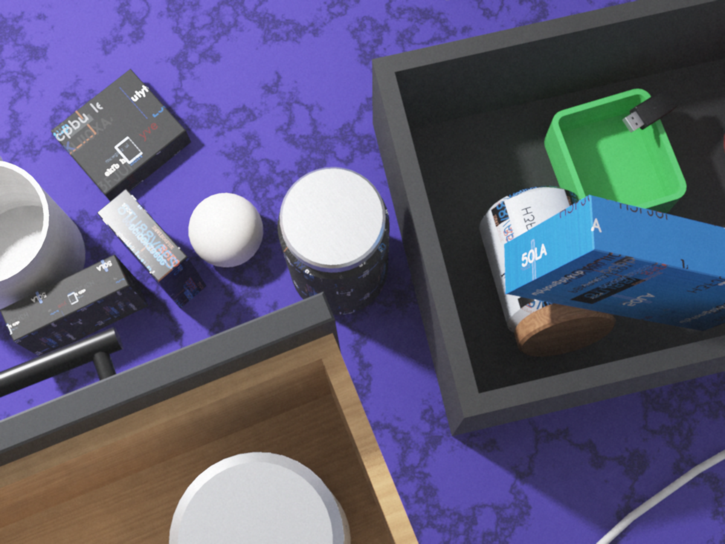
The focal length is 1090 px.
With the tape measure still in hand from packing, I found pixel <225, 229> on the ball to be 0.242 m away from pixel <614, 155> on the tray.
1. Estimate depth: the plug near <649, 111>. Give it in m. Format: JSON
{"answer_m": 0.632}
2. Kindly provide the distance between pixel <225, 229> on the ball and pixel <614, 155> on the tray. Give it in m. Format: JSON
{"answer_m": 0.242}
